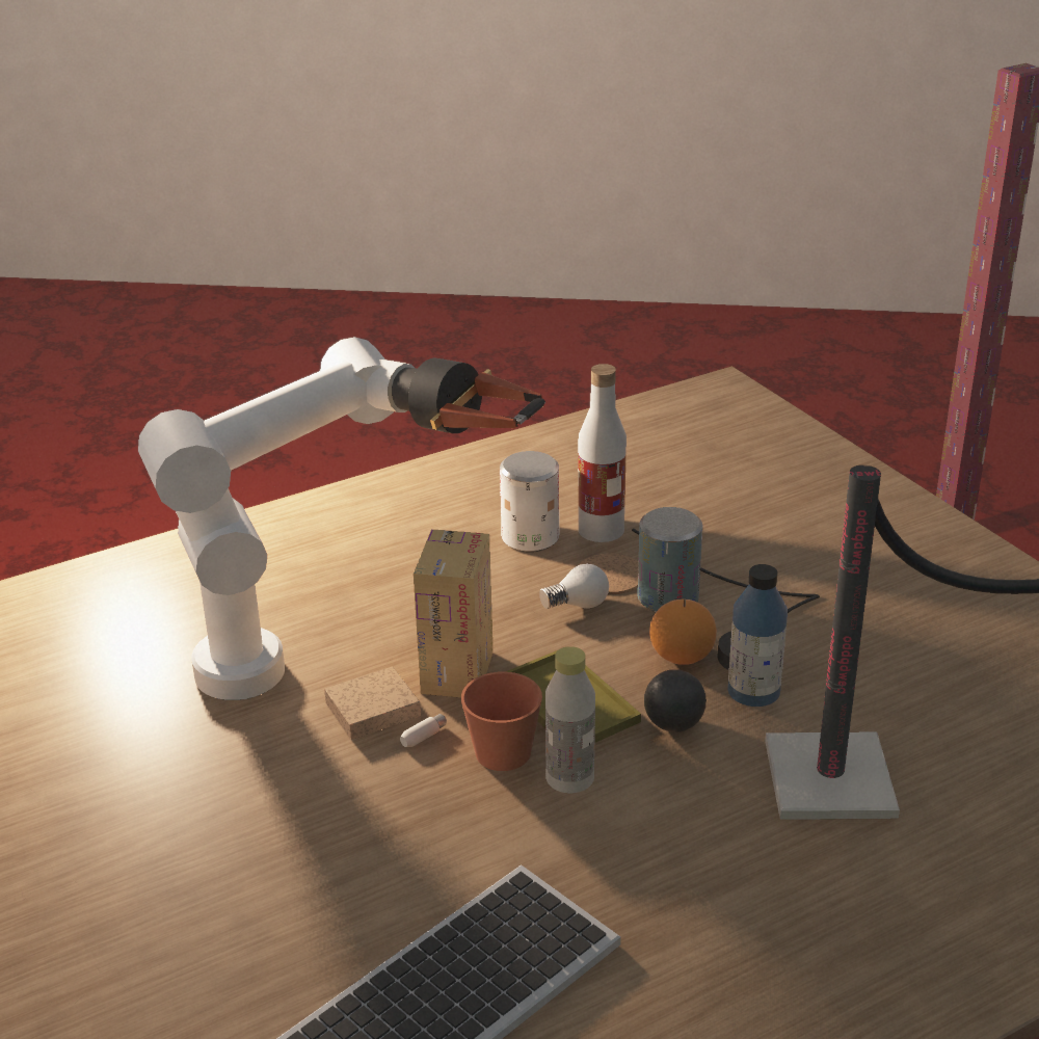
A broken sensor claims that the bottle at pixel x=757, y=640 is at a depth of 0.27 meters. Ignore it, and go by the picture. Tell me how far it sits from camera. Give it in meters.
1.69
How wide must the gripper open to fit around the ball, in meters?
0.06
